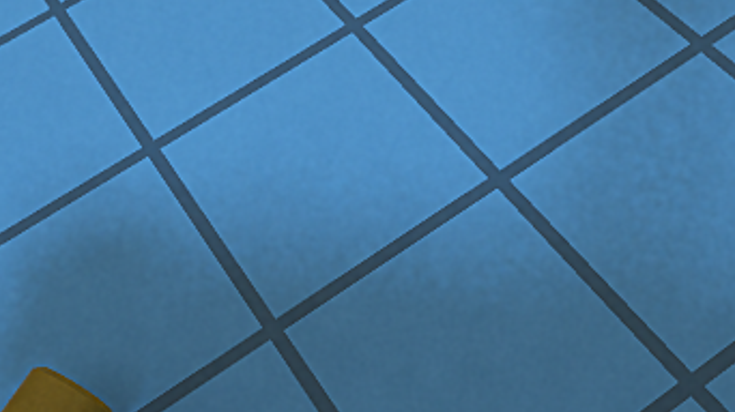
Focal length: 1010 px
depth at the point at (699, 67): 187 mm.
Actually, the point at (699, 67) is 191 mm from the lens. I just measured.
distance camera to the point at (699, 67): 191 mm.
